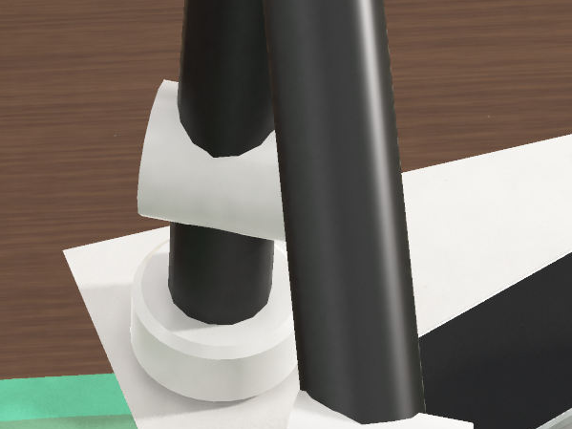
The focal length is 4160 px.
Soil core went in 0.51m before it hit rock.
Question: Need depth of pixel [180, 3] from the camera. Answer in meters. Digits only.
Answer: 3.21

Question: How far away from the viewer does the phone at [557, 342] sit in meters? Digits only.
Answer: 1.77

